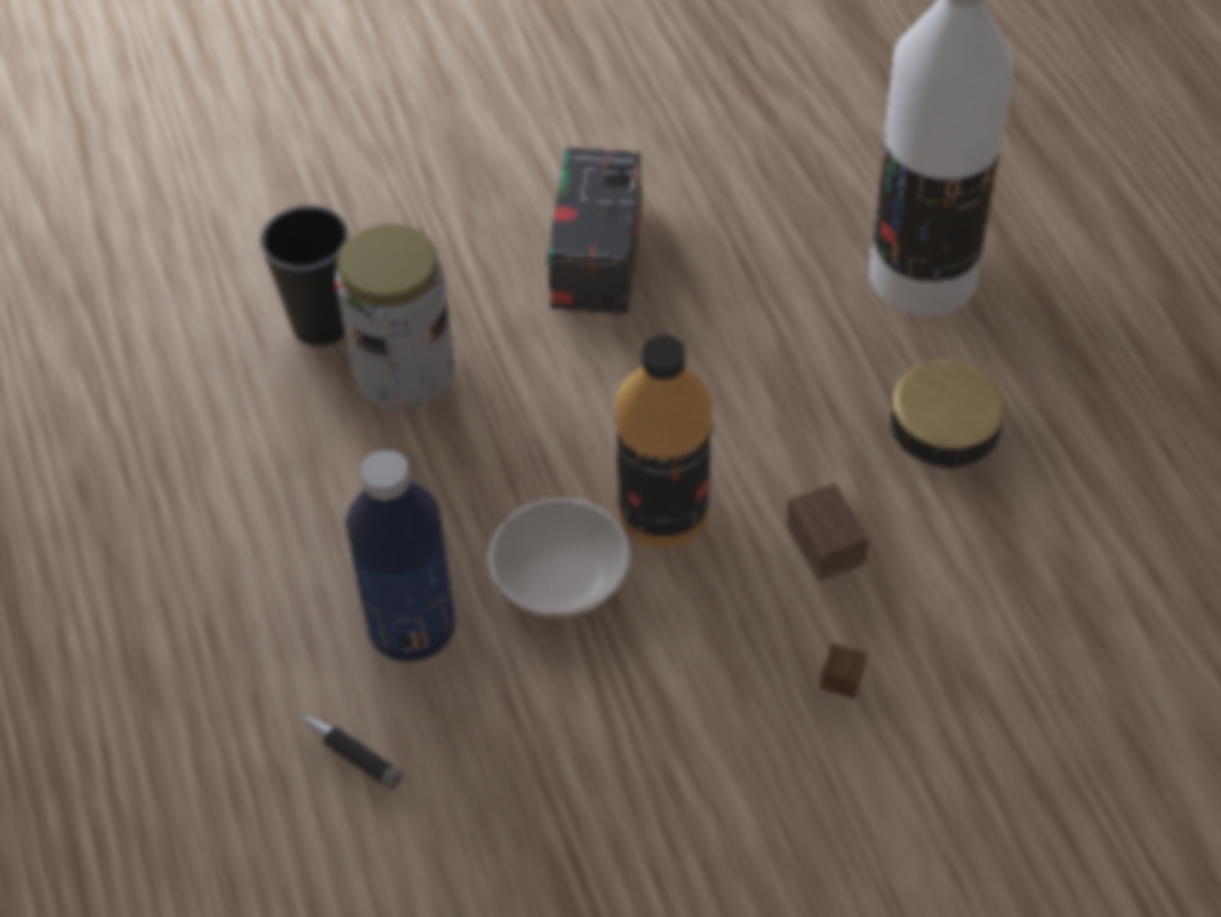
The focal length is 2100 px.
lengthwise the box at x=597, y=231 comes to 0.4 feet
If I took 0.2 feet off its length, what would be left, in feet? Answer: 0.2
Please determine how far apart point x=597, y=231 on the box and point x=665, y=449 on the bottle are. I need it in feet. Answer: 0.8
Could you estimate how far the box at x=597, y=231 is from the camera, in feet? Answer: 4.9
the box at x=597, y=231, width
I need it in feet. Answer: 0.2
